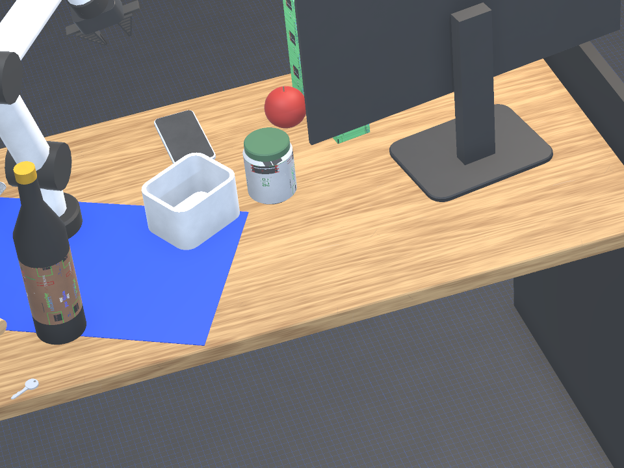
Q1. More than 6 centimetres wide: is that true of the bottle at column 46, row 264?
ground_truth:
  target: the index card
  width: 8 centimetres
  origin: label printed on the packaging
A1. Yes.

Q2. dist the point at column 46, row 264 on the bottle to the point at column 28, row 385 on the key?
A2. 18 centimetres.

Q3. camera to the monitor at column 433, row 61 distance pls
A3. 280 centimetres.

